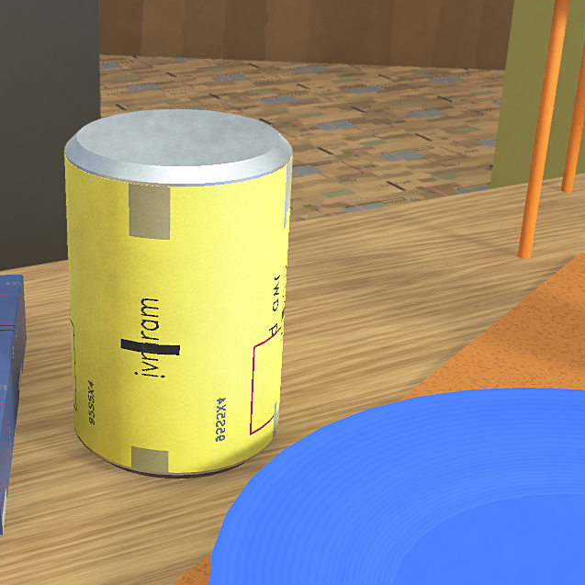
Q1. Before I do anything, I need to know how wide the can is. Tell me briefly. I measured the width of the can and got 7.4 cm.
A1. The stated value is 7.4 cm.

